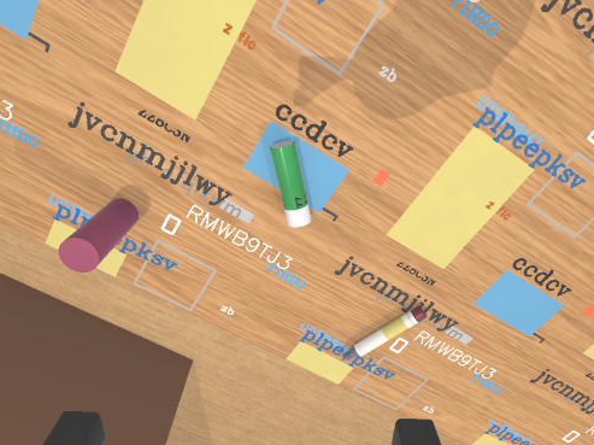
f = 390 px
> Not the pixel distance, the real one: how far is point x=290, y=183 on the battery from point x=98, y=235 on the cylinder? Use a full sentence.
The direct distance between point x=290, y=183 on the battery and point x=98, y=235 on the cylinder works out to 5.9 inches.
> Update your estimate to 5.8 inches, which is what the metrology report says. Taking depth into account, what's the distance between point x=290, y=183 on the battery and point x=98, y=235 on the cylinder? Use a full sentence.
The 3D distance between point x=290, y=183 on the battery and point x=98, y=235 on the cylinder comes to 5.8 inches.
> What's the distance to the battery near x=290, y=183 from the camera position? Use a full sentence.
Seen from the camera, the battery near x=290, y=183 lies at a depth of 12.2 inches.
